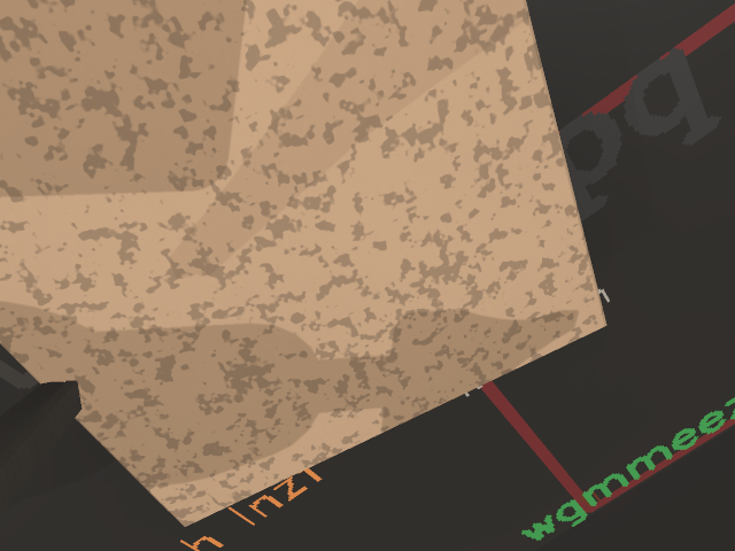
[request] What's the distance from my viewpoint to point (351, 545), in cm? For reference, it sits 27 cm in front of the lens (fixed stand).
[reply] 27 cm.
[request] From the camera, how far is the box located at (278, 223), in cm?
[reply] 15.4 cm.
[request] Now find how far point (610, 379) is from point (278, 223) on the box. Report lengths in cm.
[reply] 16.2 cm.
